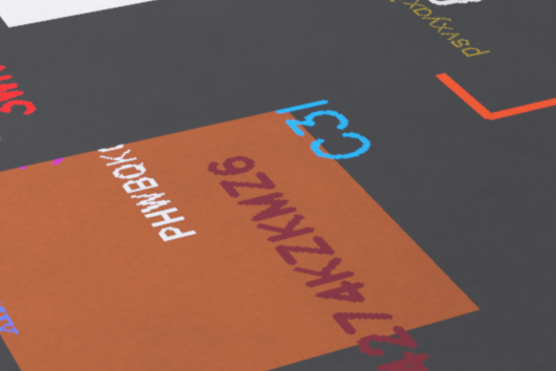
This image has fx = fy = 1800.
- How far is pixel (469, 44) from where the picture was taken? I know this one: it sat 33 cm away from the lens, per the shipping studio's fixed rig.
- 33 cm.
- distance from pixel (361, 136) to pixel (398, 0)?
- 5.3 cm.
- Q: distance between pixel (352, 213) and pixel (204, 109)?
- 4 cm.
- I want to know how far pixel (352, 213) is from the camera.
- 28.1 cm.
